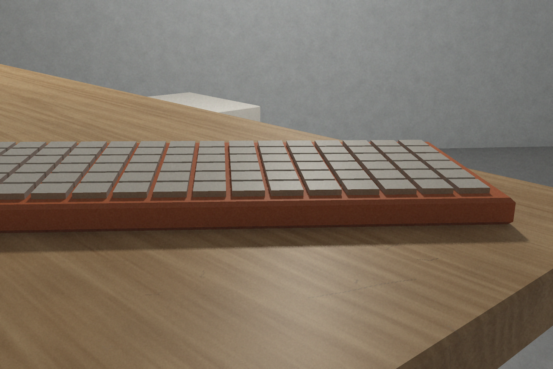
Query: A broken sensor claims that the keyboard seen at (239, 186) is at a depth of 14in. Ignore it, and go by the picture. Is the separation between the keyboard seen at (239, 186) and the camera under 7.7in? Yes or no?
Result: No.
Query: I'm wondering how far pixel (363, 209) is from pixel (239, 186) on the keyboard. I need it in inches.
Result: Approx. 2.5in.
